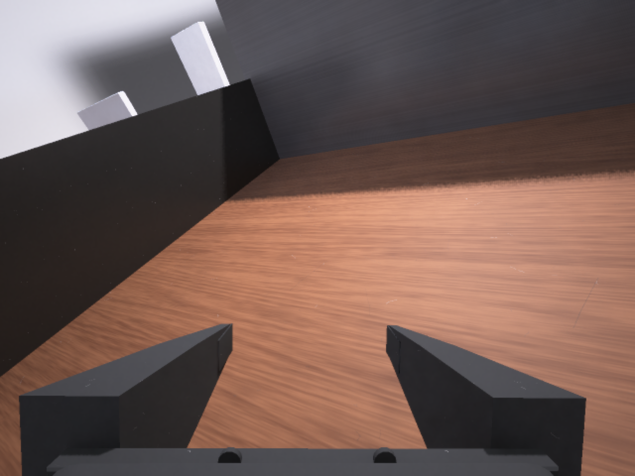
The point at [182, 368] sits 10 centimeters from the camera.
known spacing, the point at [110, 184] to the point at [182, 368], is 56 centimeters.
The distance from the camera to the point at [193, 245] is 58 centimeters.
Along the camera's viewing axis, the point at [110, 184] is 52 centimeters out.
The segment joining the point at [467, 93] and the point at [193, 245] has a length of 70 centimeters.
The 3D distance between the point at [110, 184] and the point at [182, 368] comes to 56 centimeters.
